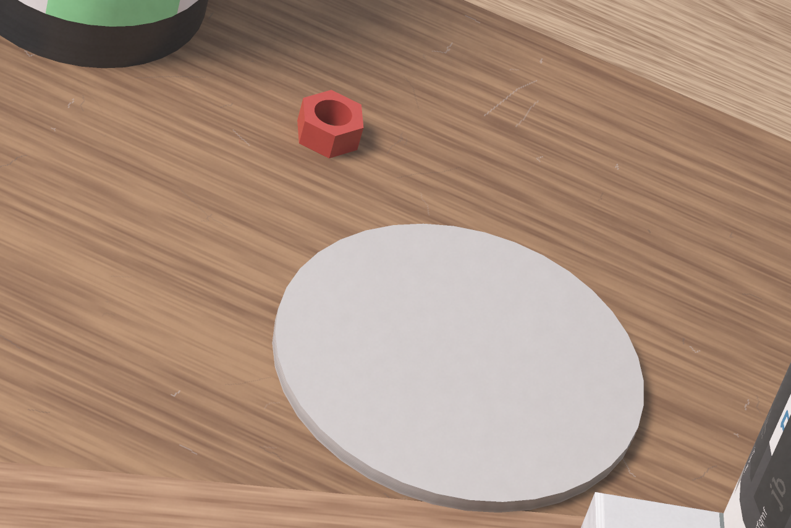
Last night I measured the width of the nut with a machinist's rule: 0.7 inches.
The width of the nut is 0.7 inches.
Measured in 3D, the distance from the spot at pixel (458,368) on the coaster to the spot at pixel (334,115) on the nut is 3.8 inches.
